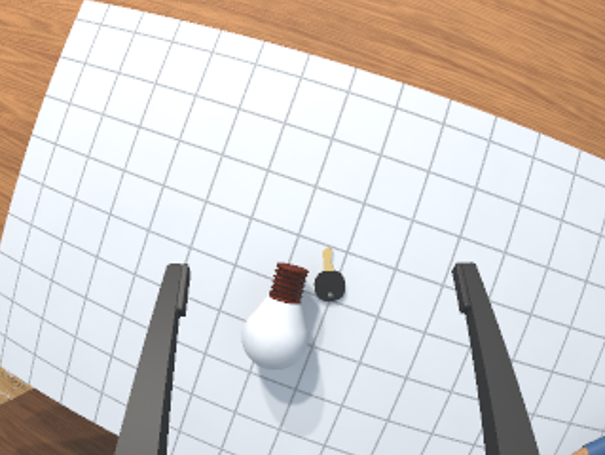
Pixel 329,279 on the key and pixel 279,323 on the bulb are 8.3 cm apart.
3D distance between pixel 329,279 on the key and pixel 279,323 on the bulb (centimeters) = 8.3
